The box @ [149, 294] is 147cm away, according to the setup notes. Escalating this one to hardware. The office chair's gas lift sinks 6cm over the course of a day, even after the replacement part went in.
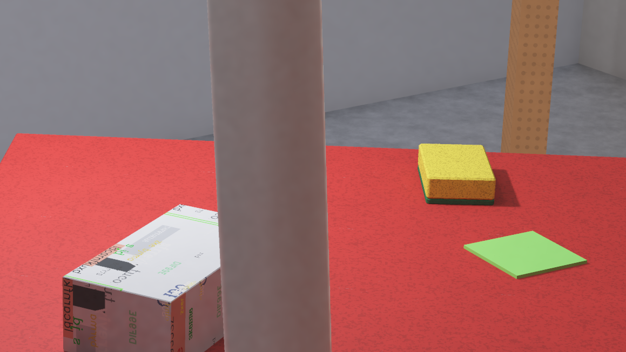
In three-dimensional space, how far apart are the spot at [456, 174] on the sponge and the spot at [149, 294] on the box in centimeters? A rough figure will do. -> 52
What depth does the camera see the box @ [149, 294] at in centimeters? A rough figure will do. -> 147
